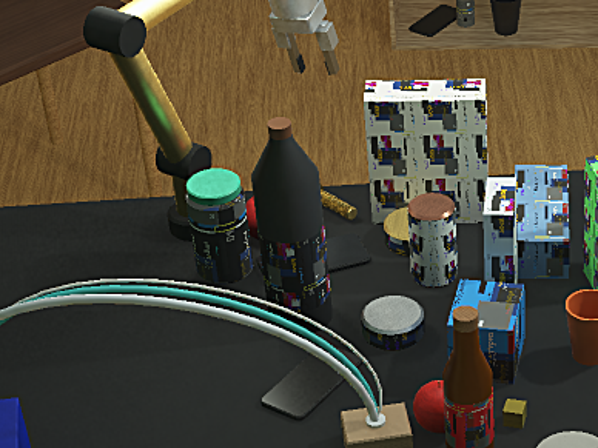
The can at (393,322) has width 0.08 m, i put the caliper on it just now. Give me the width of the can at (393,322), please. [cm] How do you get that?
Real size ≈ 8.0 cm (your figure)
Answer: 8.0 cm
